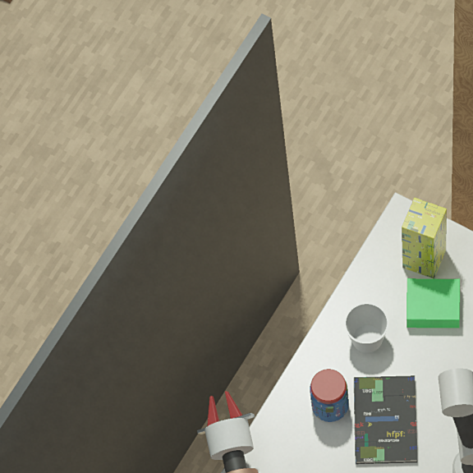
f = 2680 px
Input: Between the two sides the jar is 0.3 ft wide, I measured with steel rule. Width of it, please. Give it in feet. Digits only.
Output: 0.3
